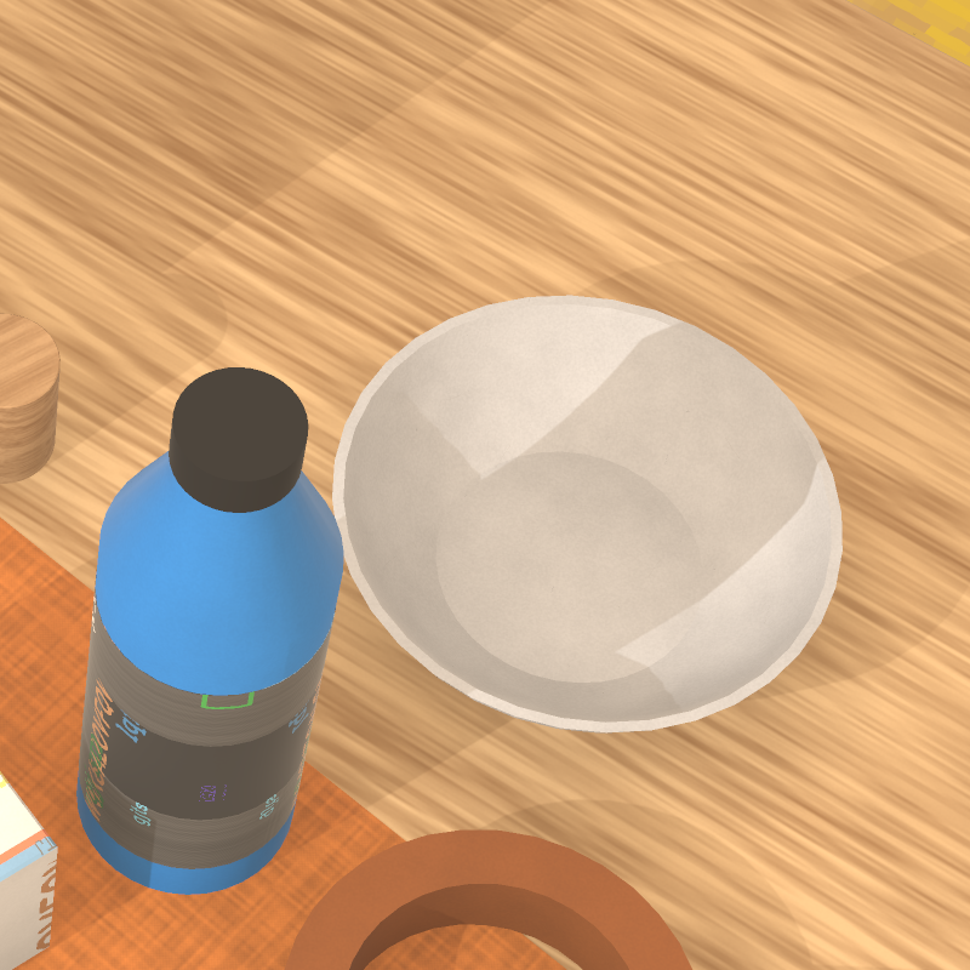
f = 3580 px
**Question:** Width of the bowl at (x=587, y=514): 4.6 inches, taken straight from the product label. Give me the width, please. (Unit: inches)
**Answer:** 4.6

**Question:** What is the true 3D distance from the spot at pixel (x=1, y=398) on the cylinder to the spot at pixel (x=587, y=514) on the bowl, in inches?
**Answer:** 5.6

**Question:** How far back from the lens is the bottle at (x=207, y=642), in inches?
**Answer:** 27.5

